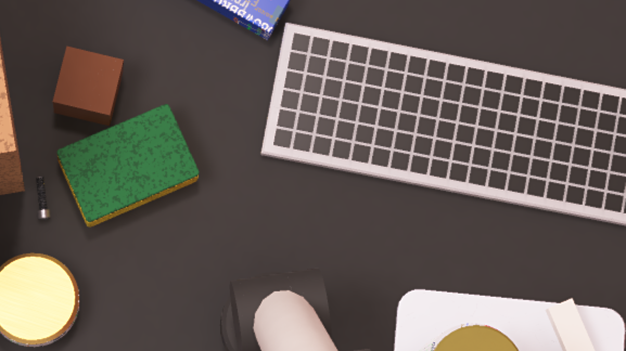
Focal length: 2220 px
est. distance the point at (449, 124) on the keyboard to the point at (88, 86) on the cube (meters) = 0.35
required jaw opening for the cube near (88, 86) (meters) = 0.06
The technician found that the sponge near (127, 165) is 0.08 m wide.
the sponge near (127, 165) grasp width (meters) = 0.08
